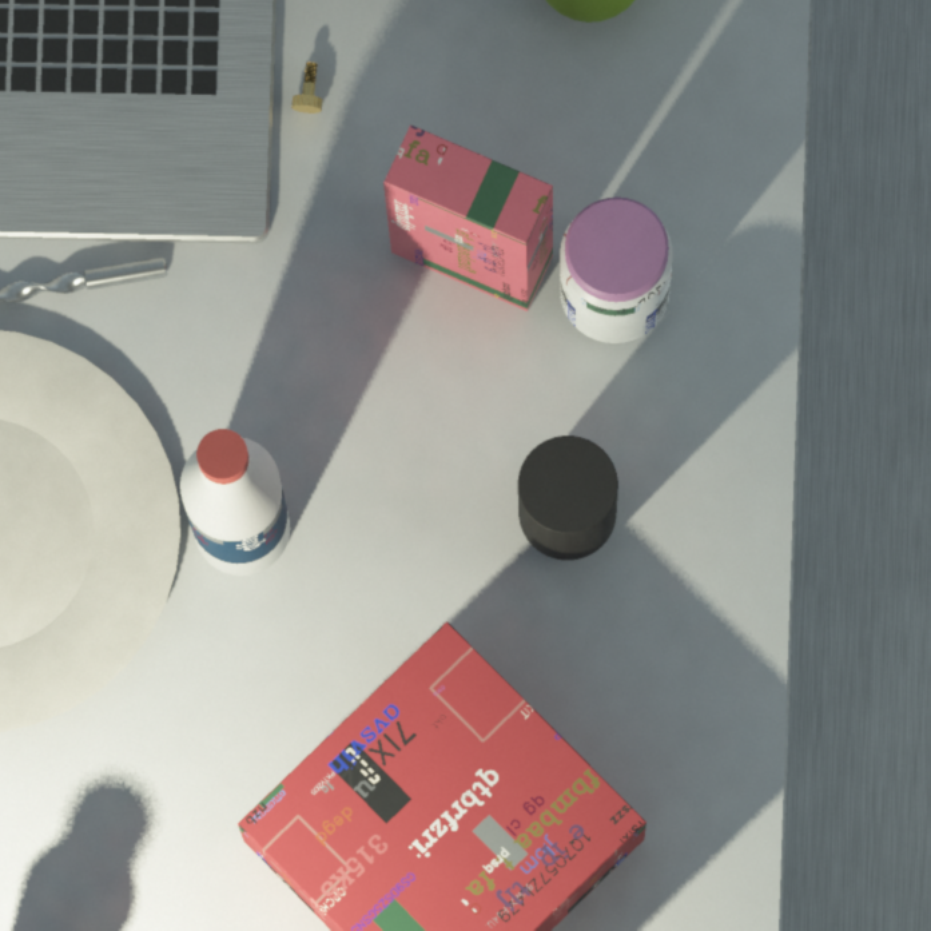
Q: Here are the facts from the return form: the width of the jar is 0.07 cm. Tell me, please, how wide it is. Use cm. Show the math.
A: 0.07 cm can't be right, so I'll go by the picture.
Distance ≈ 363.4 cm
Endpoints: (560, 270), (671, 270)
Span in the image = 671 − 560 = 111 px
Focal length ≈ 6000 px
Physical span = distance × span in the image ÷ focal length = 363.4 × 111 ÷ 6000 = 6.7 cm
